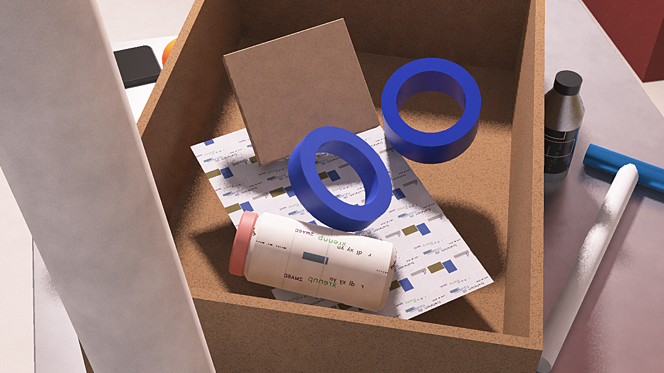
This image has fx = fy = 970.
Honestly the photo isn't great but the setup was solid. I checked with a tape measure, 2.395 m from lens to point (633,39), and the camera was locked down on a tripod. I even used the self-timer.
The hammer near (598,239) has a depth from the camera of 0.902 m.
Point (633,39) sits 2.395 m from the camera.
